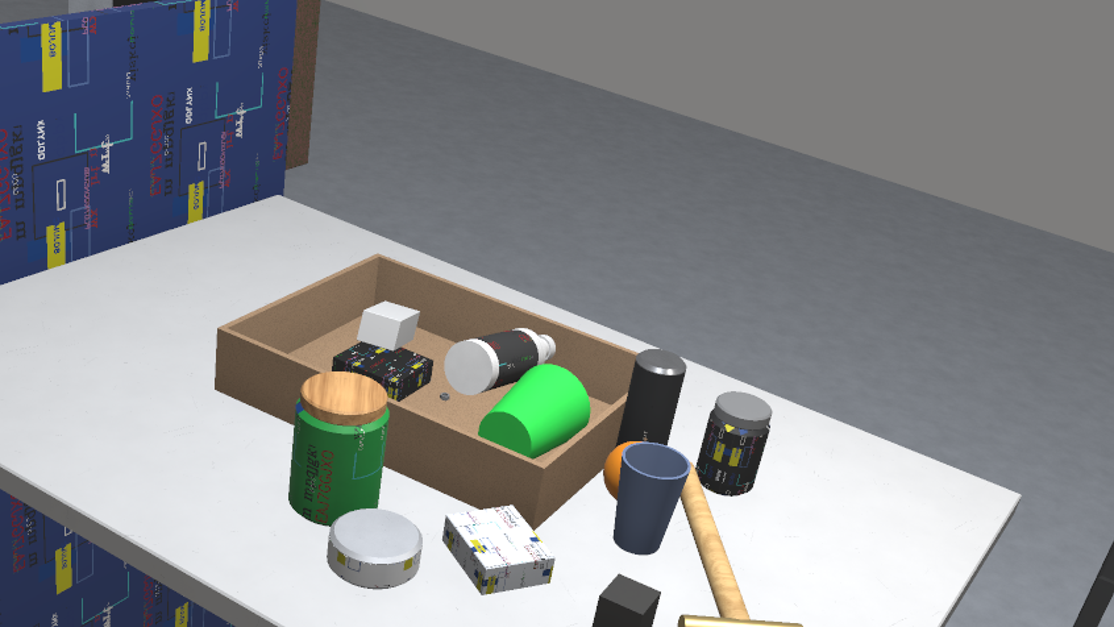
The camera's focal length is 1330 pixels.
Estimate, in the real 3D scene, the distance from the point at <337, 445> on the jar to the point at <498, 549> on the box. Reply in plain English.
They're about 17 cm apart.
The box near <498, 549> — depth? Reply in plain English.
Roughly 122 cm.
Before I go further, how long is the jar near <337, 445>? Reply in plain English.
I'd say 14 cm.
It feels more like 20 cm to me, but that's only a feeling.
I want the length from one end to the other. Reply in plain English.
About 14 cm.
